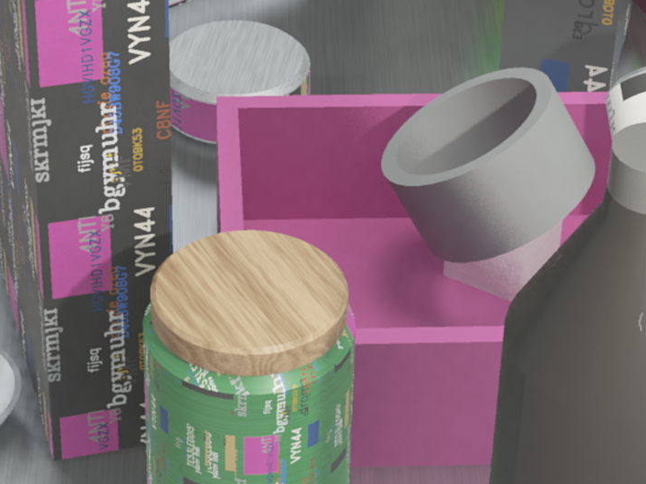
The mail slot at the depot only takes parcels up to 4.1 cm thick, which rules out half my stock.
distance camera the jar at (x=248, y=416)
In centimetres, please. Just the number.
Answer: 91.8
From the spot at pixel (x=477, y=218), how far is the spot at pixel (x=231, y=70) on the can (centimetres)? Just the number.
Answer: 24.2
